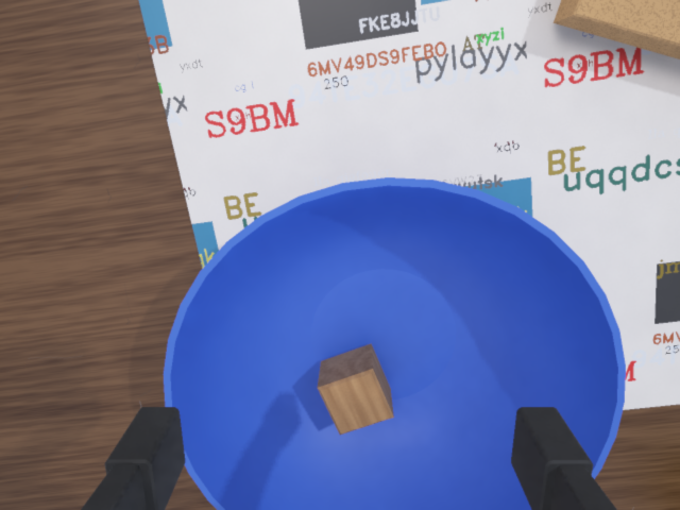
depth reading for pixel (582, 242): 26 cm
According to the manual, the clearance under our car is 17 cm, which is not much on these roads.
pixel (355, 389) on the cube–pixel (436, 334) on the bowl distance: 6 cm
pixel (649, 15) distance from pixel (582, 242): 11 cm
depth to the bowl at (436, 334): 27 cm
